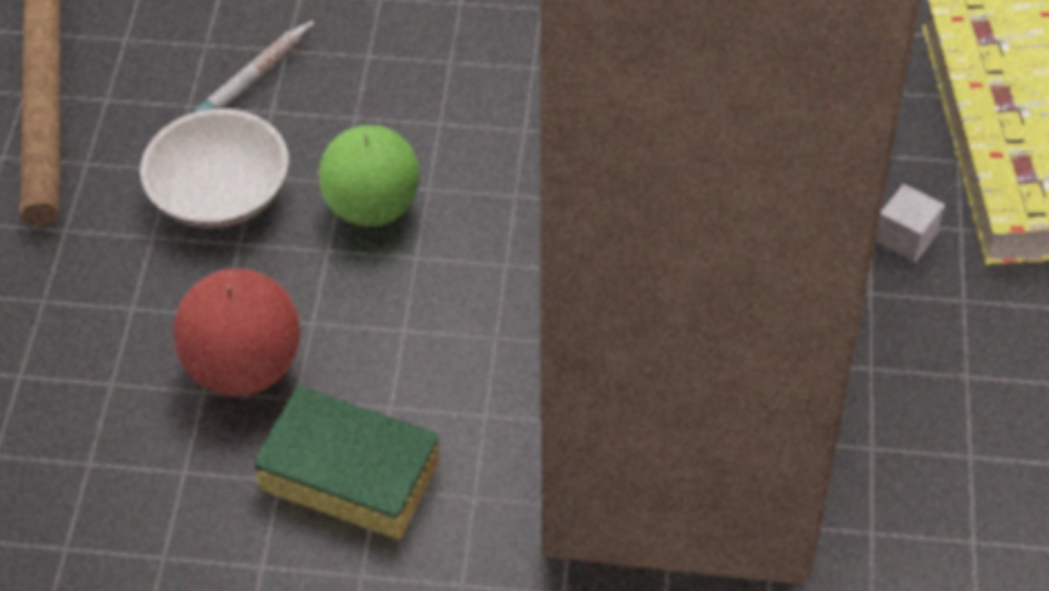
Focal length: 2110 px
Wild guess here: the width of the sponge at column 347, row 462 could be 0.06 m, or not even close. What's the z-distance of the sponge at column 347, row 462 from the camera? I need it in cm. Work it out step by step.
Physical size ≈ 6.5 cm
Edges: (328, 511), (366, 408)
Size in pixels = √((366 - 328)² + (511 - 408)²) = 110 px
Depth = focal length · physical size / size in pixels = 2110 · 6.5 / 110 = 124.7 cm
